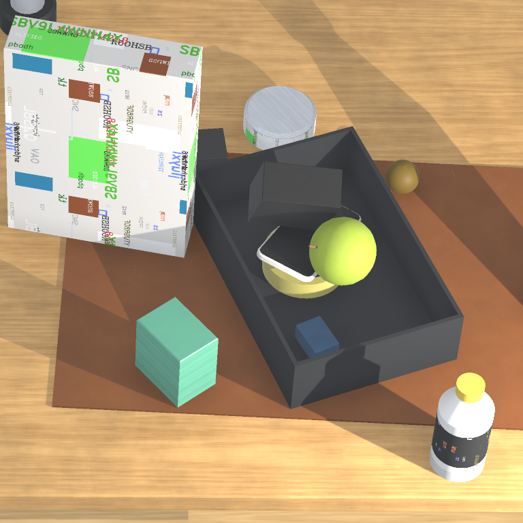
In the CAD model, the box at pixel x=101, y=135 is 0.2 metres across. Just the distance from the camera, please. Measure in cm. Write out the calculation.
Real size = 20.0 cm (from the question)
Endpoints: (5, 120), (196, 152)
Apparent size = sqrt((196 - 5)**2 + (152 - 120)**2) = 194 px
Focal length ~ 2750 px
Distance from the camera = focal length * real size / apparent size = 2750 * 20.0 / 194 = 283.5 cm
